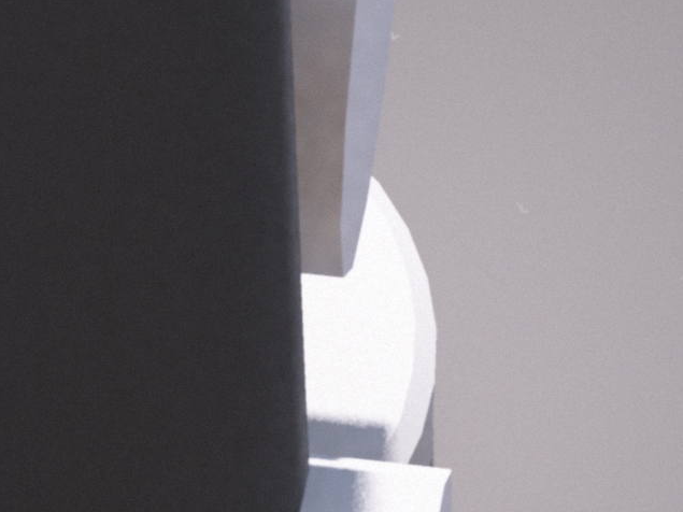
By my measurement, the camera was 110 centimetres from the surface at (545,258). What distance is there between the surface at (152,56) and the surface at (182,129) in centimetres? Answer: around 1.3 centimeters
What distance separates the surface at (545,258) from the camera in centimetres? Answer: 110 centimeters
